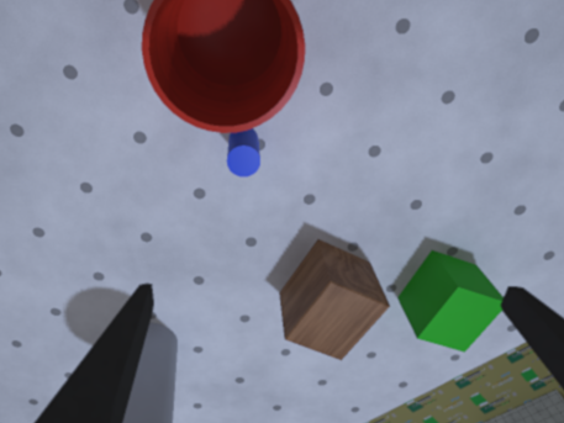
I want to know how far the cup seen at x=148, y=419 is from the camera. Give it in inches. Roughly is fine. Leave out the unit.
11
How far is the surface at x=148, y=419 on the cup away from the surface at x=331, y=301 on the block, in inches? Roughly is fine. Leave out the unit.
6
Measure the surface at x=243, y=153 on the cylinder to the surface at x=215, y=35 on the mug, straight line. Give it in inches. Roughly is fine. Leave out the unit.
3
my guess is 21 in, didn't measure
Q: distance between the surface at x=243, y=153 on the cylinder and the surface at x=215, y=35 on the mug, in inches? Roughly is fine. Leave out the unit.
3
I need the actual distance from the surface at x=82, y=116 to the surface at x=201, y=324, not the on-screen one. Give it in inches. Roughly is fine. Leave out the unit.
8
